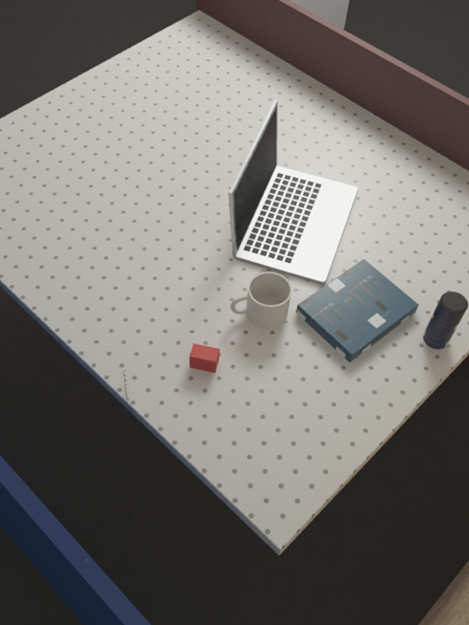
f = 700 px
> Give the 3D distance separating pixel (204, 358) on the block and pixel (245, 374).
9 centimeters
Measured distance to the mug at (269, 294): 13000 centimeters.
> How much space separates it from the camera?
13000 centimeters can't be right. It looks like about 150 centimeters.
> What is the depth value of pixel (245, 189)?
149 centimeters
